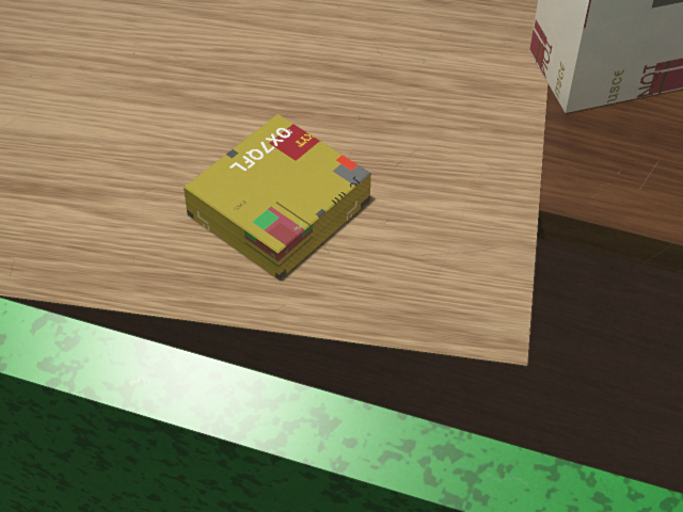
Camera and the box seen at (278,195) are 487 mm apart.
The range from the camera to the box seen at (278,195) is 487 mm.
